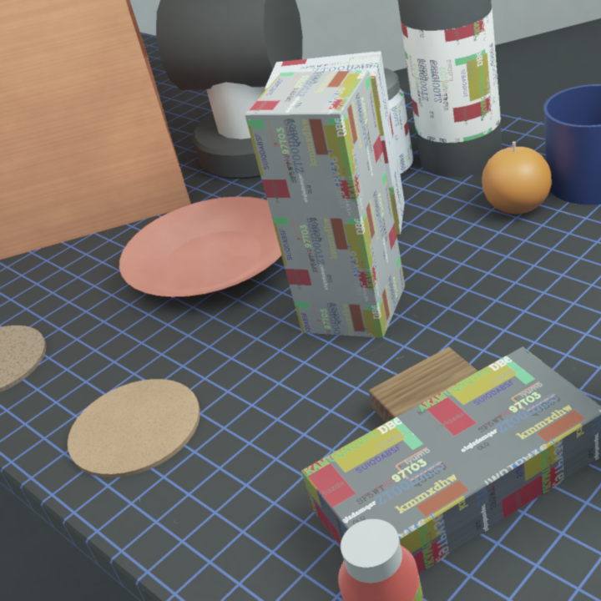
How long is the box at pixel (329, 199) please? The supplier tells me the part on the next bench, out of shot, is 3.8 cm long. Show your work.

Depth ≈ 69.8 cm
Endpoints: (303, 71), (347, 335)
Apparent span = √((347 - 303)² + (335 - 71)²) = 268 px
Focal length ≈ 900 px
Physical span = depth × apparent span / focal length = 69.8 × 268 / 900 = 20.8 cm
